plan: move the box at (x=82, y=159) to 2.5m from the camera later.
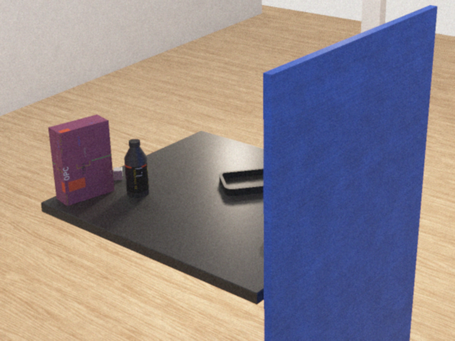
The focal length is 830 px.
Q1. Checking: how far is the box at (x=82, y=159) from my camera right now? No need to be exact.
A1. 2.1m

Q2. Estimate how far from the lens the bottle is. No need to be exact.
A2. 2.2m

